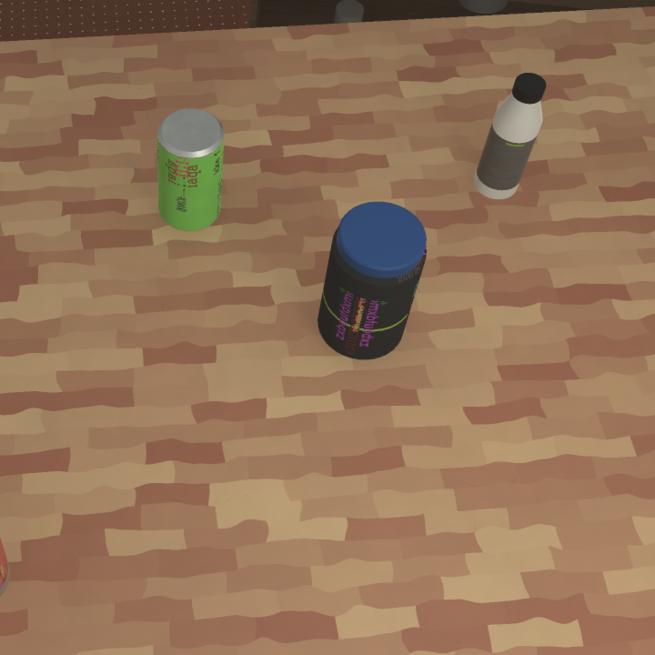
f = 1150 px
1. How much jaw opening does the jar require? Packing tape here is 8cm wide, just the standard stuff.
8.1cm
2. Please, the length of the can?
13cm
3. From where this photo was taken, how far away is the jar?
101.3cm
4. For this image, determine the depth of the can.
112.6cm
